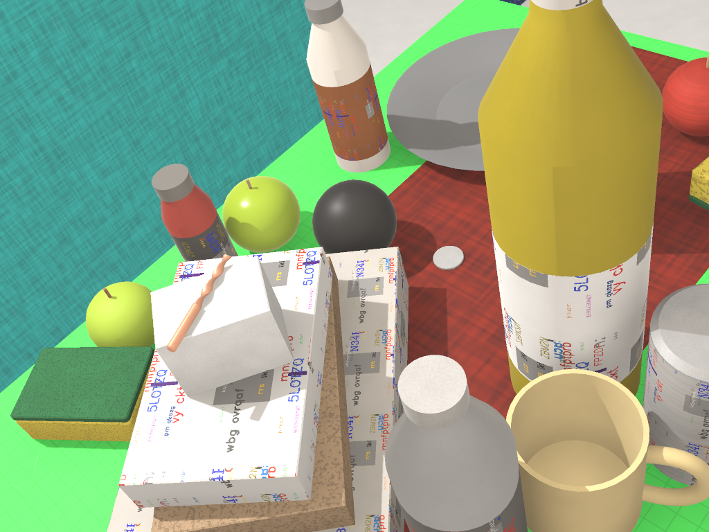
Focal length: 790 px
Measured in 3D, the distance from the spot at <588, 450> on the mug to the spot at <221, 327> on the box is 0.25m.
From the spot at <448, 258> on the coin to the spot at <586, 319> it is 0.218m.
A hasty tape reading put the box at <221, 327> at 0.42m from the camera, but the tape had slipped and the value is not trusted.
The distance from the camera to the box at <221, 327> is 0.447m.
